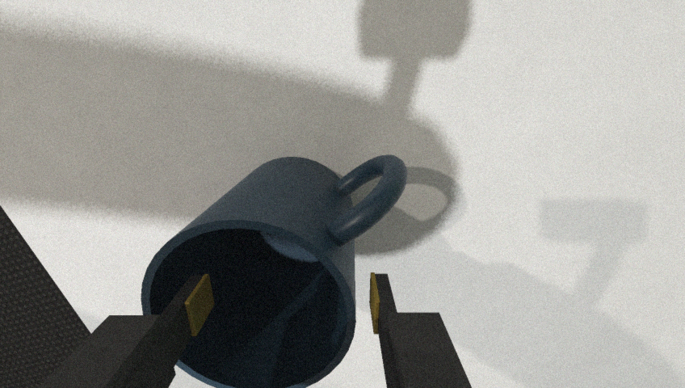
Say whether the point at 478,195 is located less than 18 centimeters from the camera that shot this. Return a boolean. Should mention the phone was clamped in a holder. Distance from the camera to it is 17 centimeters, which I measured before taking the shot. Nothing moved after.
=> True
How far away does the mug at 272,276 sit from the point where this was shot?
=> 16.8 centimeters
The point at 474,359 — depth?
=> 20.9 centimeters
